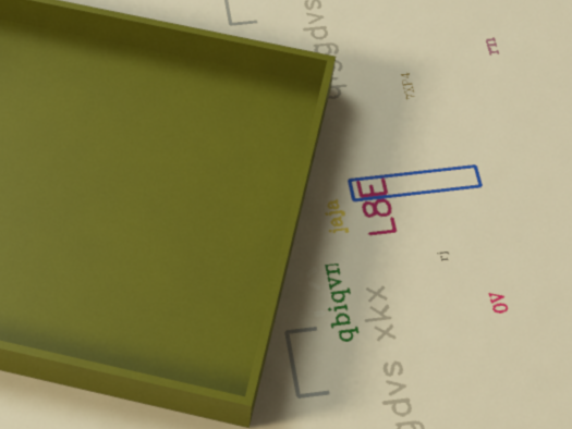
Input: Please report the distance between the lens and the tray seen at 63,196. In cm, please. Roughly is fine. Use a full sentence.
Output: The camera sees the tray seen at 63,196 at a depth of 57 cm.
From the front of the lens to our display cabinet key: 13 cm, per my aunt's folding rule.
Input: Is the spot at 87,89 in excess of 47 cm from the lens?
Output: yes
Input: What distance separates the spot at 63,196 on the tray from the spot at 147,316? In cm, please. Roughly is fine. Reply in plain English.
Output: Straight-line distance, the spot at 63,196 on the tray to the spot at 147,316: 6 cm.
